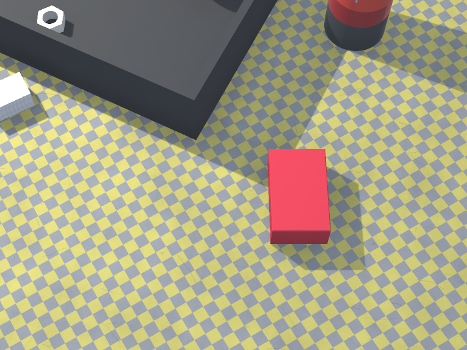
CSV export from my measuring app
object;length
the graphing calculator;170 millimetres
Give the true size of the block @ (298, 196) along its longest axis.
roughly 85 millimetres
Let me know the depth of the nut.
roughly 944 millimetres
